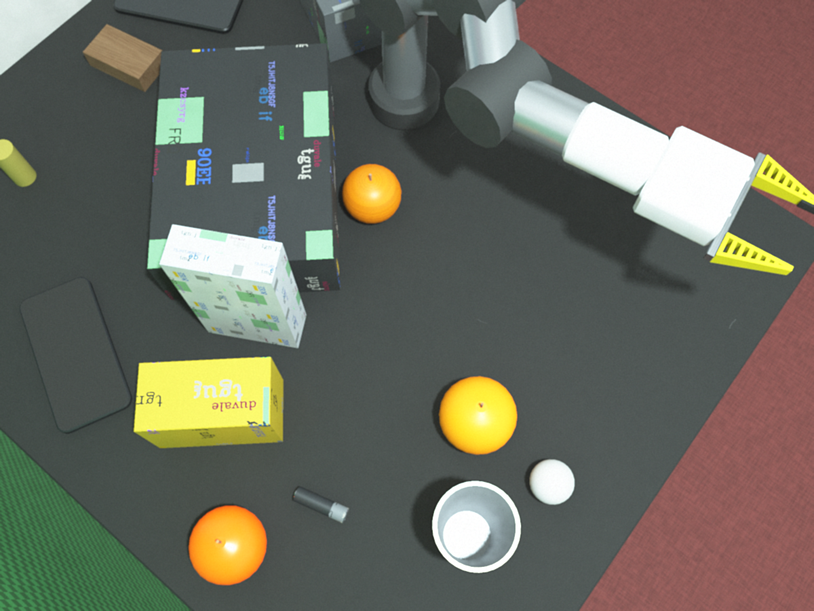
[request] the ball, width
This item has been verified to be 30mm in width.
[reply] 30mm
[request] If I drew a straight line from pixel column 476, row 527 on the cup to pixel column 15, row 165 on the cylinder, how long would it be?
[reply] 458mm
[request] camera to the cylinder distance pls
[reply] 611mm
